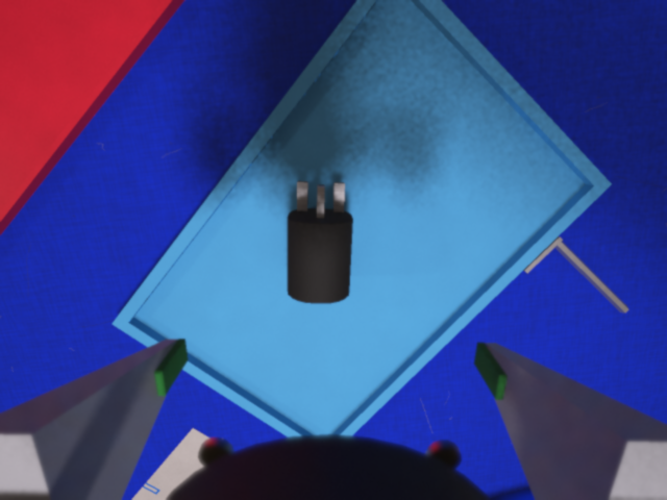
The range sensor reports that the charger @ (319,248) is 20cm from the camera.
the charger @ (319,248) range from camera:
20cm.
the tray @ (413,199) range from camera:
24cm.
